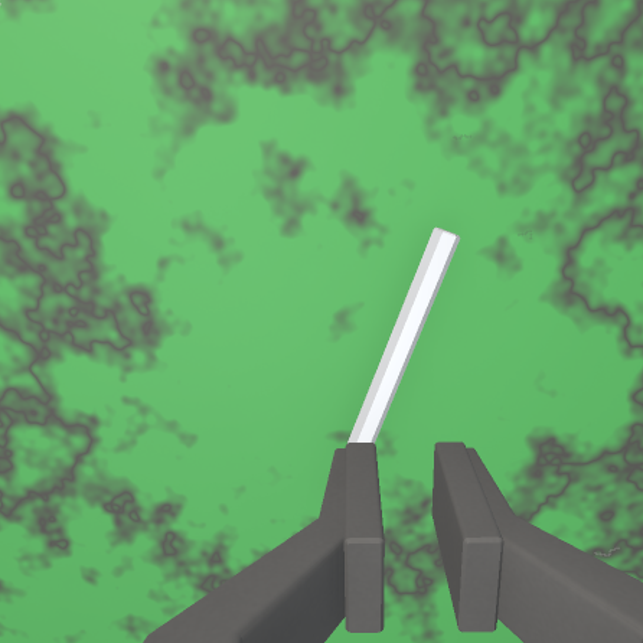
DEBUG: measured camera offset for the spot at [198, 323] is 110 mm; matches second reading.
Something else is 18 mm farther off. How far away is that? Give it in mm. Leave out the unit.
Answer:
128
